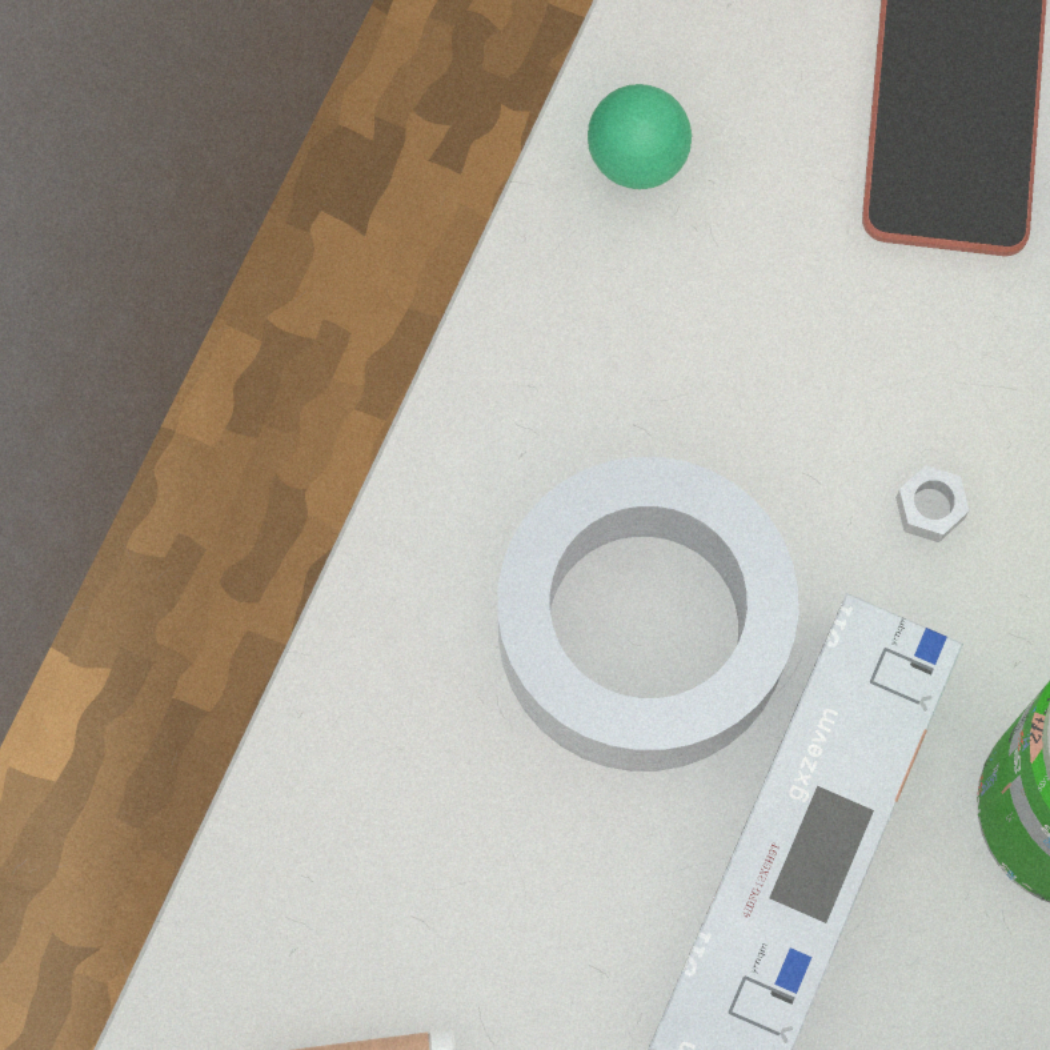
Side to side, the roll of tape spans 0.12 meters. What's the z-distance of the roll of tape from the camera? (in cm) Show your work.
Physical size: about 12.0 cm, as given
Edges: (497, 614), (797, 614)
Size in pixels = 797 - 497 = 300 px
Focal length: about 2960 px
Depth = focal length * physical size / size in pixels = 2960 * 12.0 / 300 = 118.4 cm
